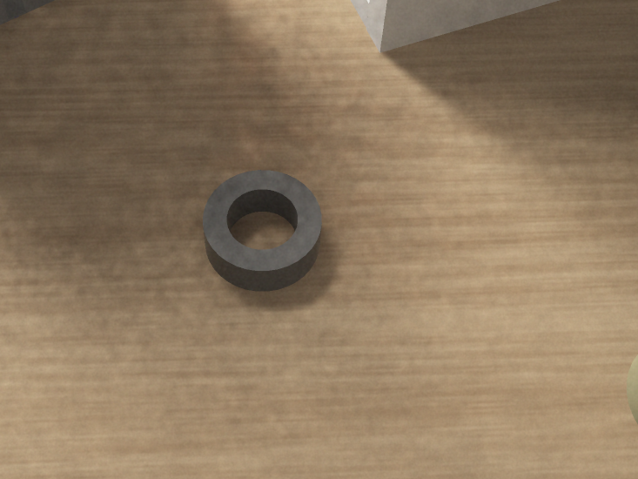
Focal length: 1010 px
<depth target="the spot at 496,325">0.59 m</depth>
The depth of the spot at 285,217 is 0.62 m.
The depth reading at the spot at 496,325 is 0.59 m.
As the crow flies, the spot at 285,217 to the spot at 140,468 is 0.18 m.
